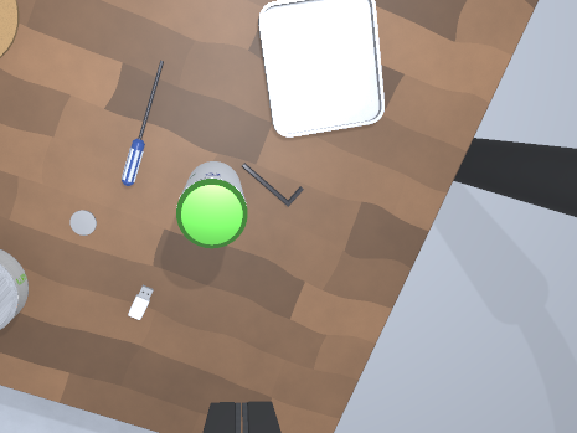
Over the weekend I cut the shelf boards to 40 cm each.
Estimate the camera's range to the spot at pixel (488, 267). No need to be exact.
140 cm.

